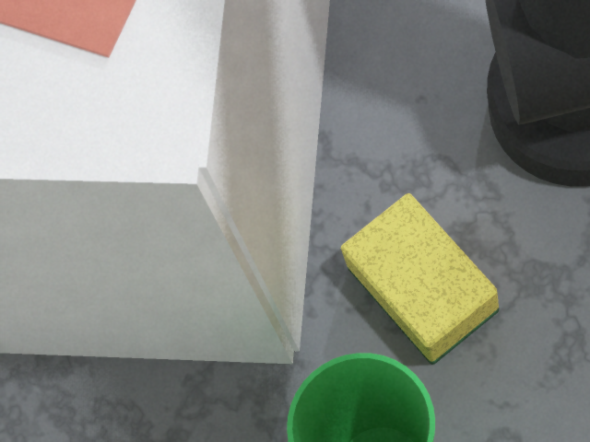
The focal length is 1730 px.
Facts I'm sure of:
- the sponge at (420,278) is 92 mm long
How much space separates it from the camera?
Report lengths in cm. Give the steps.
Real size = 9.2 cm, as given
Edges: (372, 221), (470, 334)
Size in pixels = √((470 - 372)² + (334 - 221)²) = 150 px
Distance from the camera = focal length × real size / size in pixels = 1730 × 9.2 / 150 = 106.1 cm
